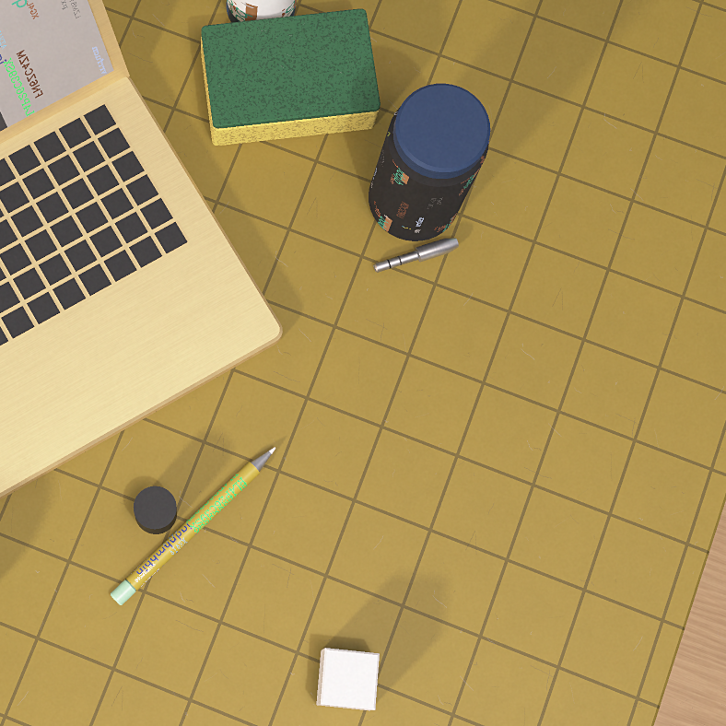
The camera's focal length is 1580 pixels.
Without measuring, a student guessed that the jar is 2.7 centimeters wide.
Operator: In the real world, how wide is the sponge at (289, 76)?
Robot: 7.9 centimeters
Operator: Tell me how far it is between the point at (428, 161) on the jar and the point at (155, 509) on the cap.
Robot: 26.9 centimeters
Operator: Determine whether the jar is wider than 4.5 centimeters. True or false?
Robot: True
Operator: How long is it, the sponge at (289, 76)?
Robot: 11.1 centimeters
